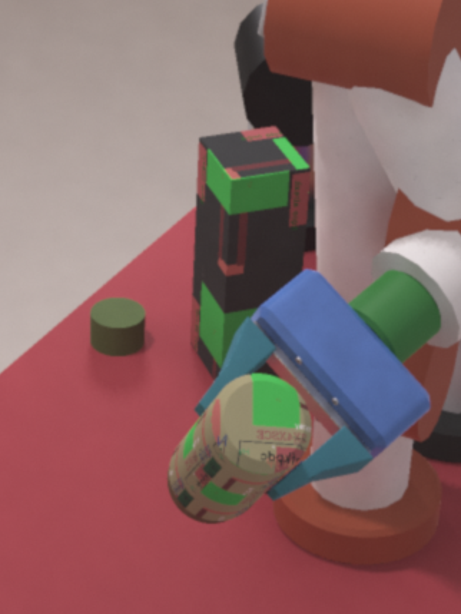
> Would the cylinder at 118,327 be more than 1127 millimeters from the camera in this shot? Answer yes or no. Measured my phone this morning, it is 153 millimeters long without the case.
Yes
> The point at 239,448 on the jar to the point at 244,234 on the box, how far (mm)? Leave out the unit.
504
